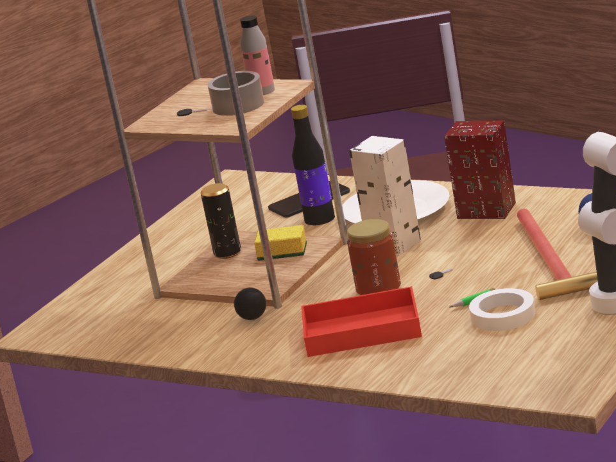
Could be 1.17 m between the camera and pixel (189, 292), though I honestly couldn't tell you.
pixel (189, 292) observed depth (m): 3.52
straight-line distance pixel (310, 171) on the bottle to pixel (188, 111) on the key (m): 0.33
